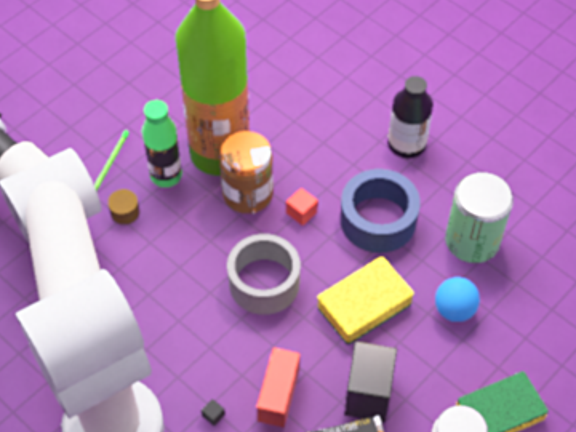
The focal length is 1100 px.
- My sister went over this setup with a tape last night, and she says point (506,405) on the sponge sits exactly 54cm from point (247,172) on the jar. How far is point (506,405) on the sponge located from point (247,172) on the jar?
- 54cm
